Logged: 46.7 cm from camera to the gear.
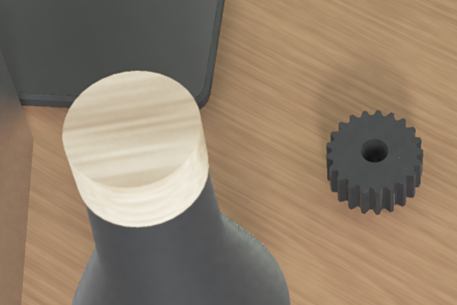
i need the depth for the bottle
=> ~28.7 cm
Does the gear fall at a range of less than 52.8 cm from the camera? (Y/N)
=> Y
